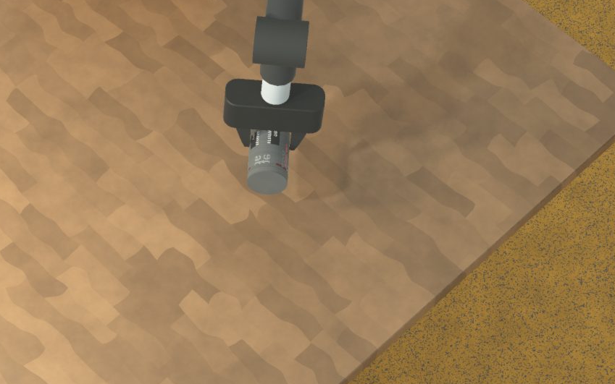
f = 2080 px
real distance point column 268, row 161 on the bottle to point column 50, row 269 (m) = 0.39
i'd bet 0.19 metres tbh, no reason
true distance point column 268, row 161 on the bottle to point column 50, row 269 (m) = 0.39
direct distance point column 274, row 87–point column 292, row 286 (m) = 0.35
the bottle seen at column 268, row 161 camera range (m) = 3.2
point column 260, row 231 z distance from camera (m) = 3.31
